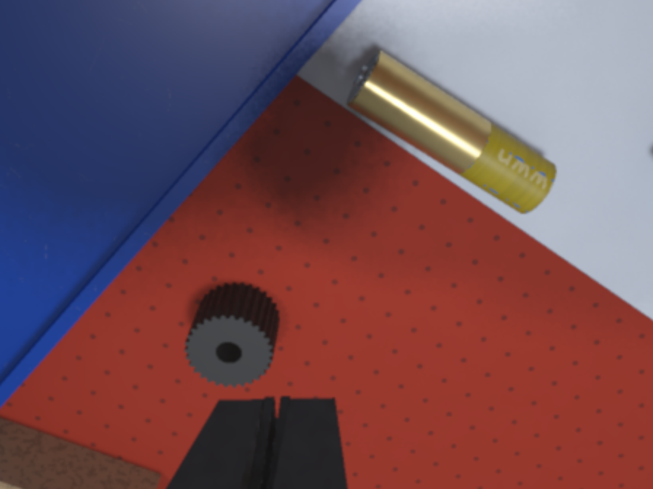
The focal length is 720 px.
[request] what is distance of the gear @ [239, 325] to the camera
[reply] 179 millimeters
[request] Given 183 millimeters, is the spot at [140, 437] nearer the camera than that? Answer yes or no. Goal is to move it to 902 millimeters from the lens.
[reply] No
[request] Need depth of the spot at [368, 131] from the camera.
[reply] 171 millimeters
